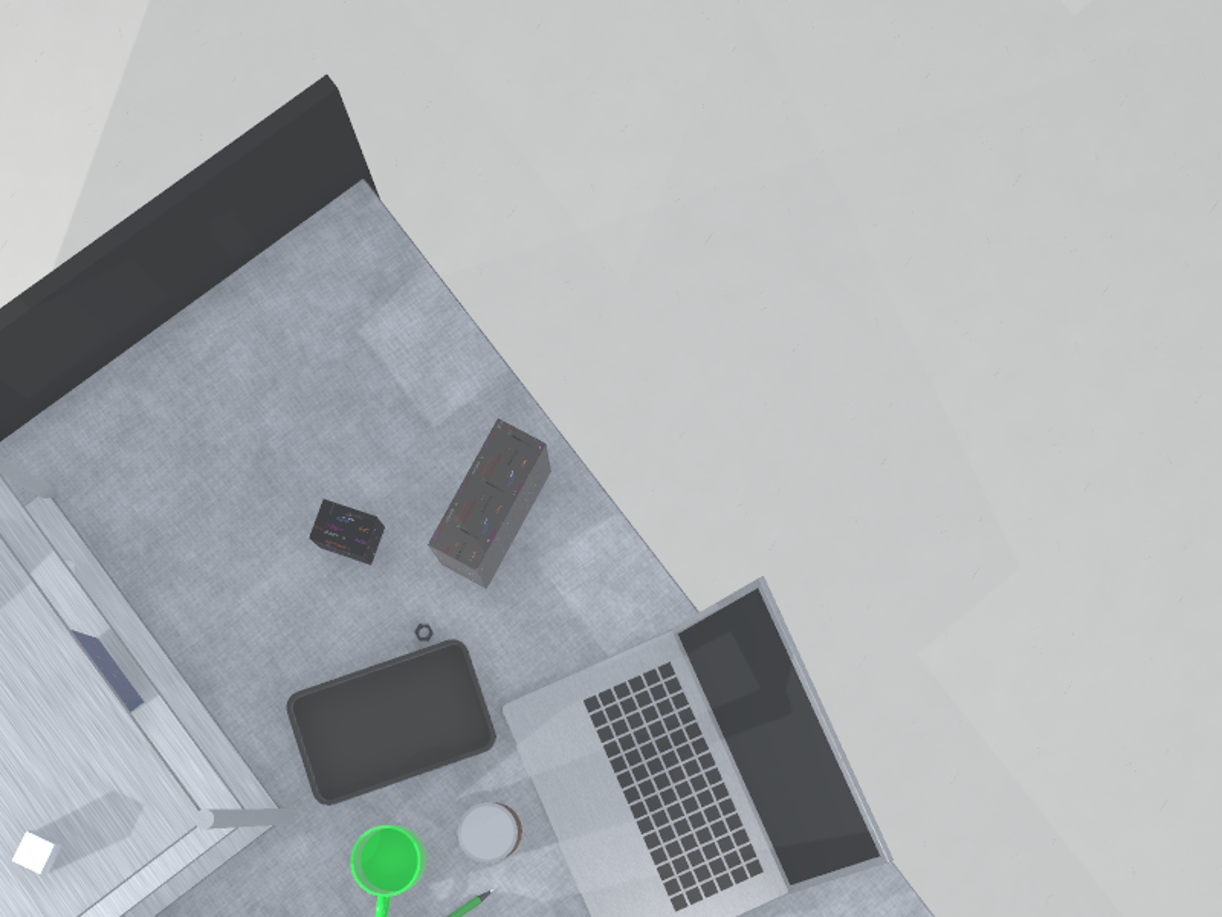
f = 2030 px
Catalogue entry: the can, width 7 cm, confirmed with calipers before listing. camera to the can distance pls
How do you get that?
Real size ≈ 7.0 cm (as stated)
Endpoints: (459, 832), (521, 832)
Size in the image = 521 - 459 = 62 px
Distance from the camera = focal length · real size / size in the image = 2030 · 7.0 / 62 = 229.2 cm
